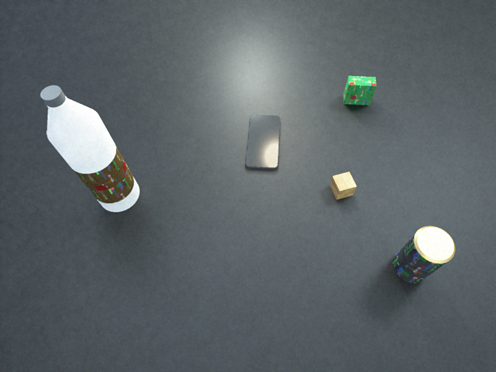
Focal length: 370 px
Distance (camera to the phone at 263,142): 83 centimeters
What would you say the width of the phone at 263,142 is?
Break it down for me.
Depth ≈ 83.0 cm, as given
Endpoints: (247, 141), (279, 143)
Span in the image = √((279 - 247)² + (143 - 141)²) = 32 px
True span = depth · span in the image / focal length = 83.0 · 32 / 370 = 7.2 cm
